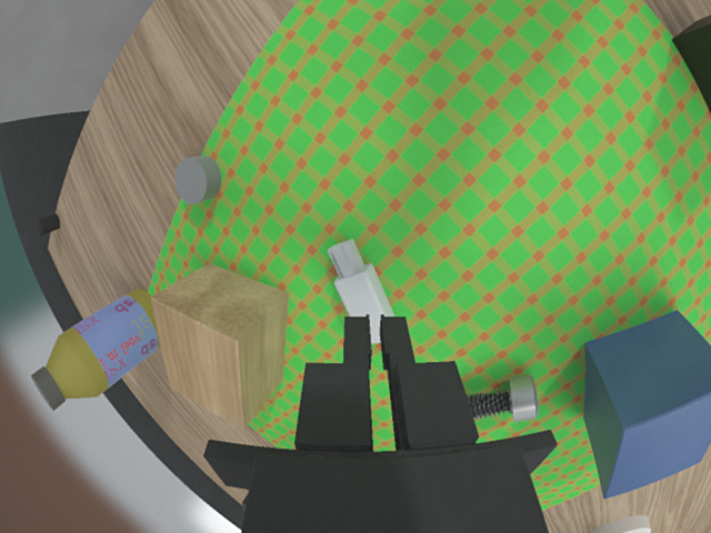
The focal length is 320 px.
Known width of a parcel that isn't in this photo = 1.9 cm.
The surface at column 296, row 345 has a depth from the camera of 19.2 cm.
